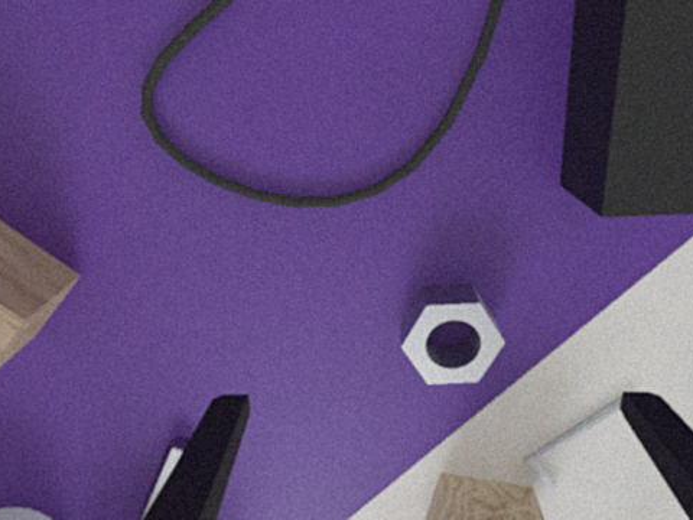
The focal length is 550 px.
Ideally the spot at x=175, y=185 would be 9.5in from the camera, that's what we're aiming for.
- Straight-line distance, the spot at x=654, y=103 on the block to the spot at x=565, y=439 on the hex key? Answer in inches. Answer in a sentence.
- The spot at x=654, y=103 on the block and the spot at x=565, y=439 on the hex key are 5.6in apart.
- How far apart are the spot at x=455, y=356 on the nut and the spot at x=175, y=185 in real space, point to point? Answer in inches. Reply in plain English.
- Straight-line distance, the spot at x=455, y=356 on the nut to the spot at x=175, y=185: 4.7in.
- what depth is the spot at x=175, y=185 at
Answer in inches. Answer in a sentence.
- The camera depth at the spot at x=175, y=185 is 7.8in.
